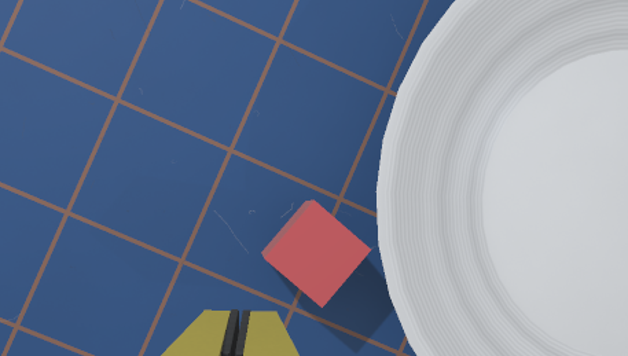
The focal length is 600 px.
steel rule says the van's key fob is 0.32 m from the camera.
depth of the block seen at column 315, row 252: 0.204 m
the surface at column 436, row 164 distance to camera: 0.225 m
